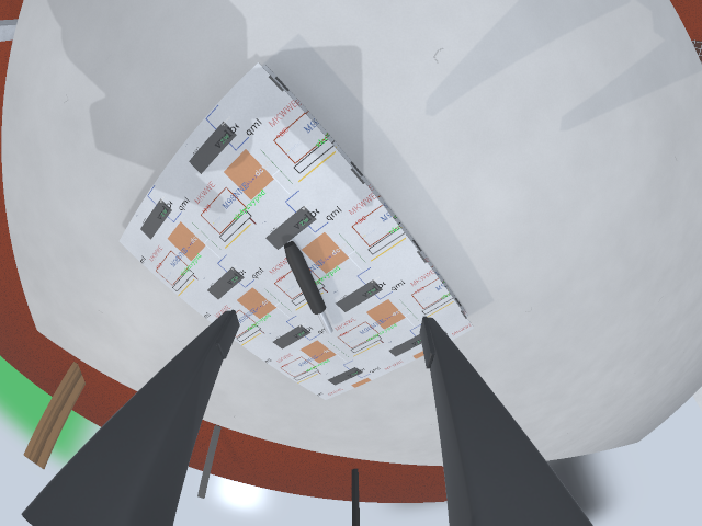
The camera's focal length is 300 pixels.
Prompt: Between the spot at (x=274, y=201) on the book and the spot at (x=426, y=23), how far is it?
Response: About 4 inches

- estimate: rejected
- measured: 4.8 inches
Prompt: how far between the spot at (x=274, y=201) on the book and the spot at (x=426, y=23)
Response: 4.8 inches

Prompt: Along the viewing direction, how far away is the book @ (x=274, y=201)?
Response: About 5.8 inches

